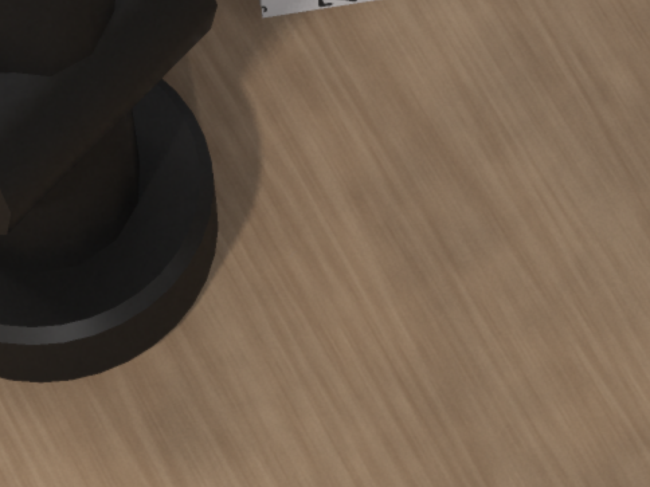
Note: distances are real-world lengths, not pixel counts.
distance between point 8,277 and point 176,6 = 13 cm.
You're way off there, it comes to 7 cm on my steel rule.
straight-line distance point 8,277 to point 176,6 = 7 cm.
